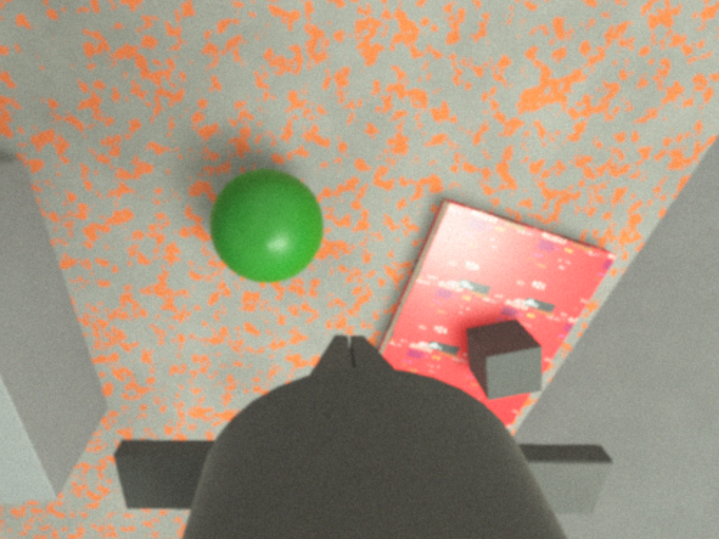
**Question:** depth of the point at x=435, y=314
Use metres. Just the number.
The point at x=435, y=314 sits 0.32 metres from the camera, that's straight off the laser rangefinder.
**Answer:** 0.32

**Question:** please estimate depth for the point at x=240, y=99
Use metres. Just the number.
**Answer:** 0.26

